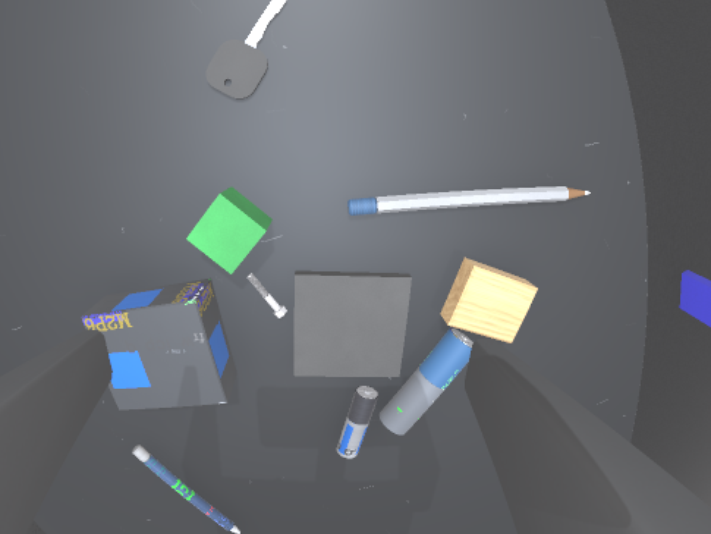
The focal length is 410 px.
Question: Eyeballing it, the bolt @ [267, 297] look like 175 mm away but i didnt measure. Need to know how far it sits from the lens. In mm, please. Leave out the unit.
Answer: 217

